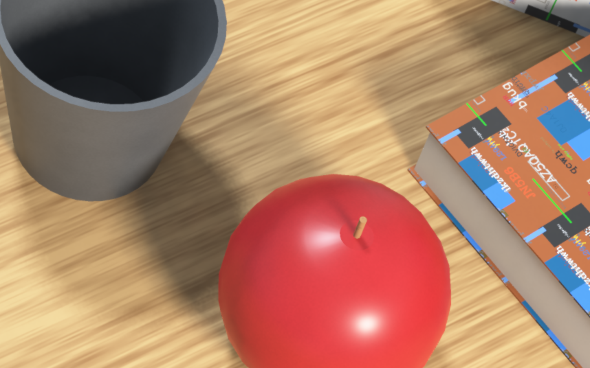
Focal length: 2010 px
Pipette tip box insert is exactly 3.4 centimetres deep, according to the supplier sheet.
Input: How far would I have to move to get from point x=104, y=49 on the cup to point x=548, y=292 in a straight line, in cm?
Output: 19.1 centimetres
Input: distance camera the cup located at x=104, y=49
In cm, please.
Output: 76.8 centimetres
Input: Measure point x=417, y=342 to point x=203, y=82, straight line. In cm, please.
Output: 11.7 centimetres
